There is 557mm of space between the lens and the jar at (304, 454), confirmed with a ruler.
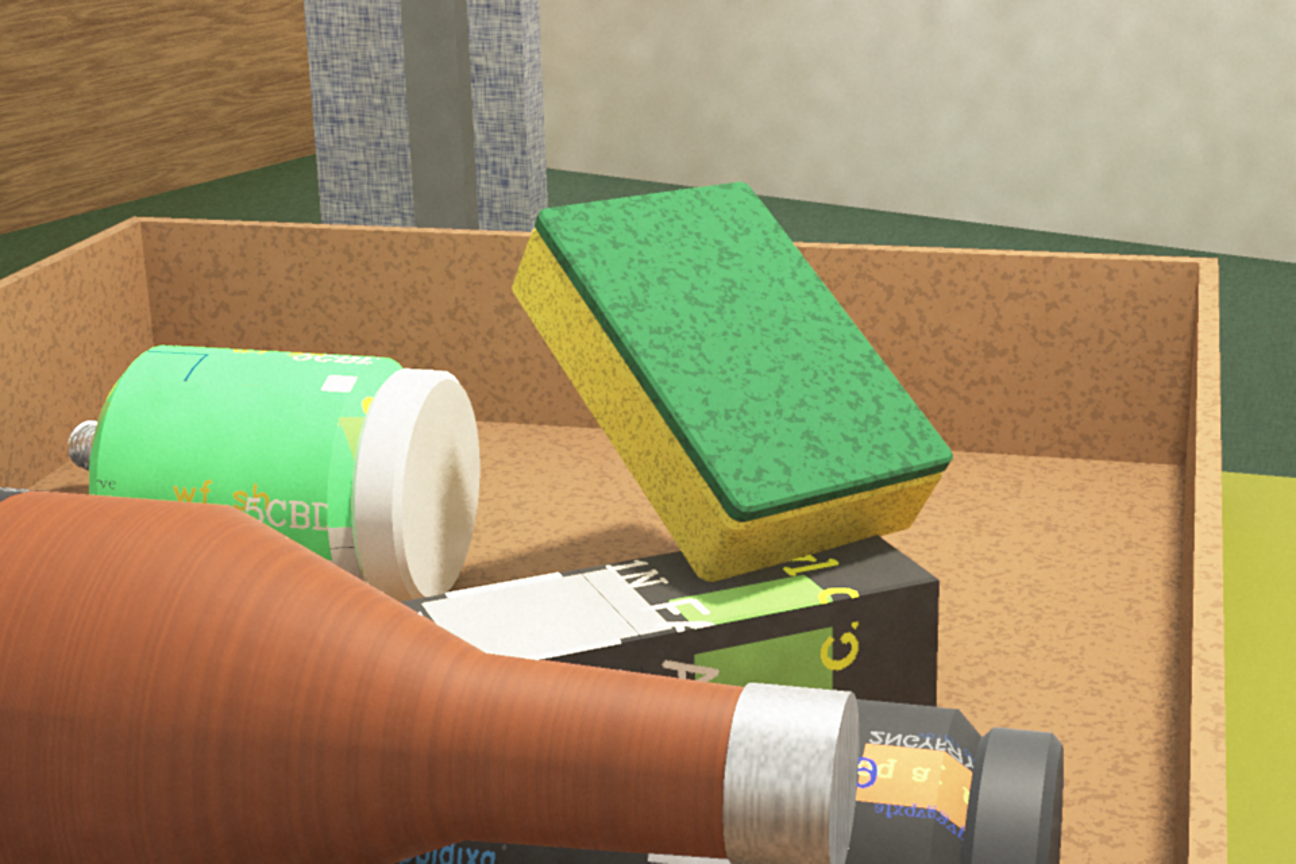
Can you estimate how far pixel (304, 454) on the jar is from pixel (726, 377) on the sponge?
122mm
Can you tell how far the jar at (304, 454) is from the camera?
557mm
